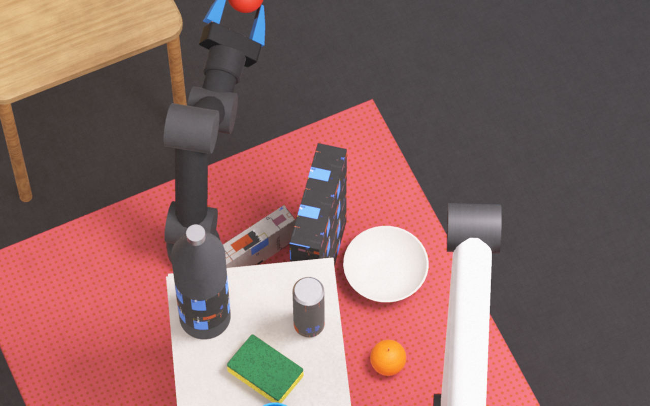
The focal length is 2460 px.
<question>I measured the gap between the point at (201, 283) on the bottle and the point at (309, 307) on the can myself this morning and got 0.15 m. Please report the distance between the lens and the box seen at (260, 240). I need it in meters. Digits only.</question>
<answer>3.45</answer>
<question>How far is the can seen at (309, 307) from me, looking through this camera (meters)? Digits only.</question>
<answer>3.12</answer>
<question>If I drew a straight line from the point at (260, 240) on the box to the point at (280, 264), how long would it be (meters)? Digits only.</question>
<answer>0.2</answer>
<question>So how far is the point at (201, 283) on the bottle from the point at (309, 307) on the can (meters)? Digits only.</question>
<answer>0.15</answer>
